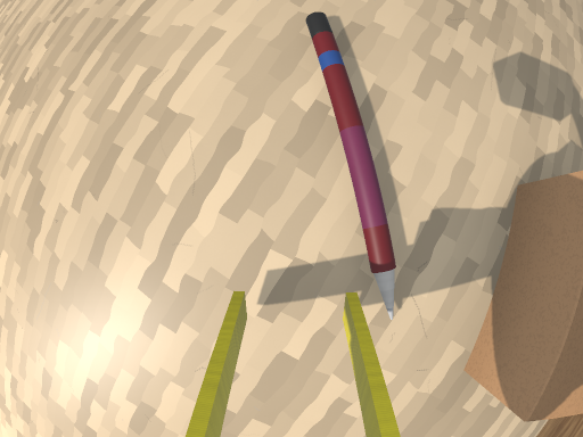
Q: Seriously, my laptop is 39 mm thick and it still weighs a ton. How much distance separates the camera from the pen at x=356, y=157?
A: Looks like 108 mm.
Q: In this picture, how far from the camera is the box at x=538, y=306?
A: 80 mm.
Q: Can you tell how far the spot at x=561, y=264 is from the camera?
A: About 73 mm.
